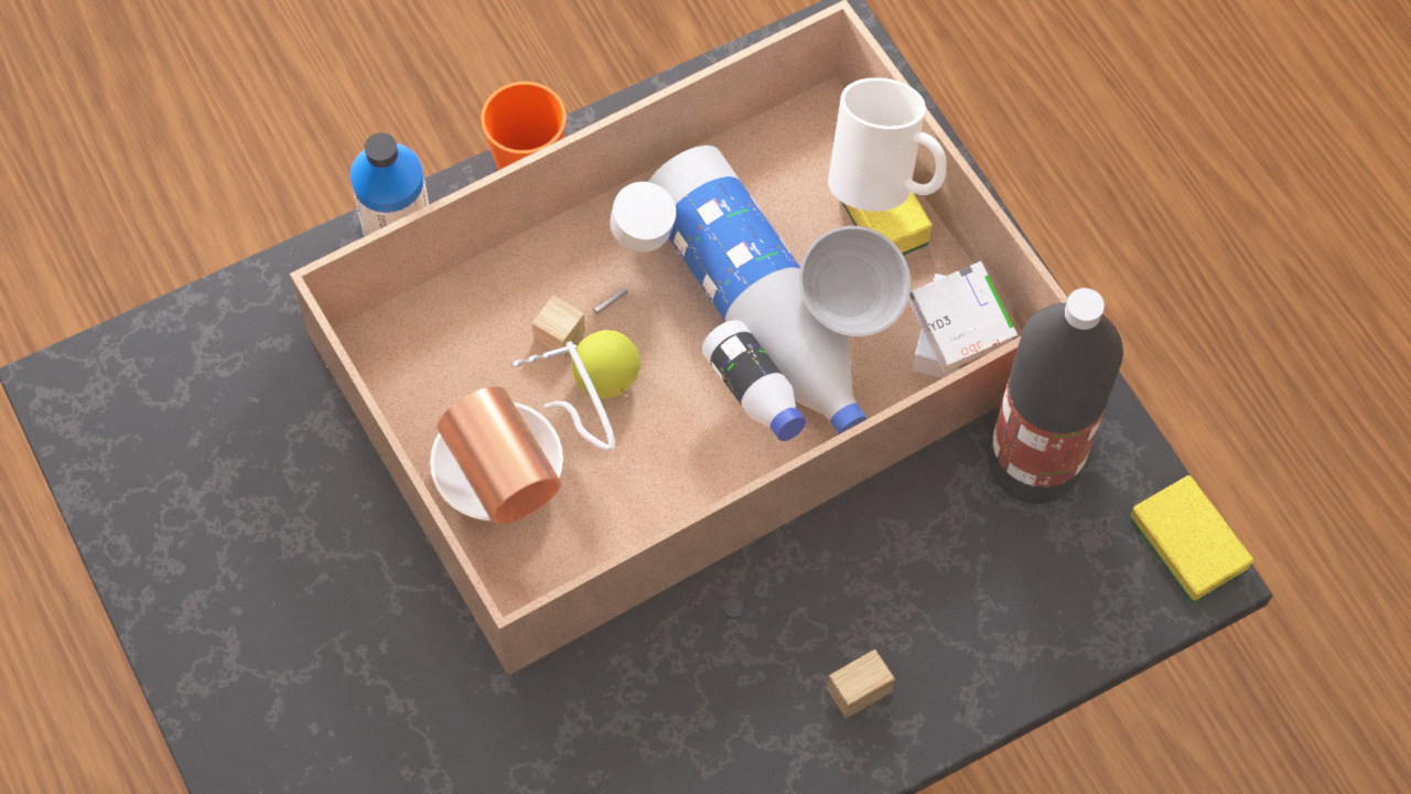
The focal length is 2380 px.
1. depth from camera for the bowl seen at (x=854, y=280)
2.22 m
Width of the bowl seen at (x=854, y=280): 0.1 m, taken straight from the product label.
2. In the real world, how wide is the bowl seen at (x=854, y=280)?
0.1 m
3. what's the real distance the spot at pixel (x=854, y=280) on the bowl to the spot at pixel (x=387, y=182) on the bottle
0.43 m
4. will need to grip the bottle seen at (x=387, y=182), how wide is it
0.07 m
